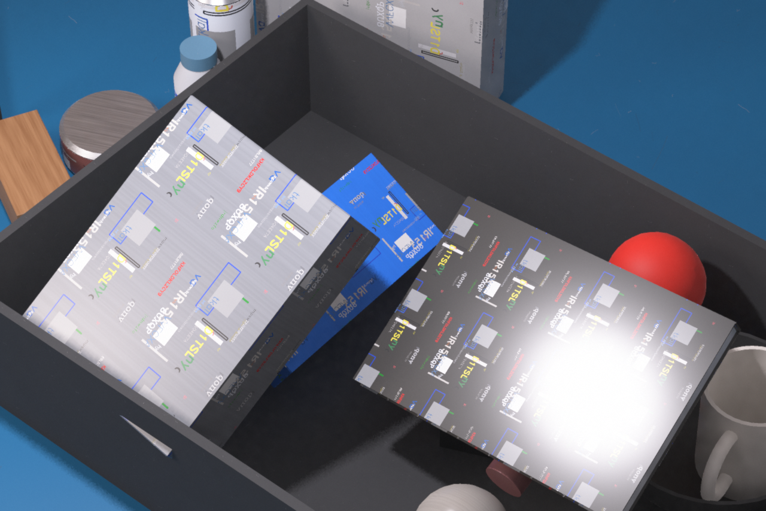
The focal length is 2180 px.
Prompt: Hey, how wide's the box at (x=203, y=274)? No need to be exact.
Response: roughly 17 cm

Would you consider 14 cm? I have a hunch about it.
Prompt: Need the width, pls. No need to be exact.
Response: roughly 17 cm

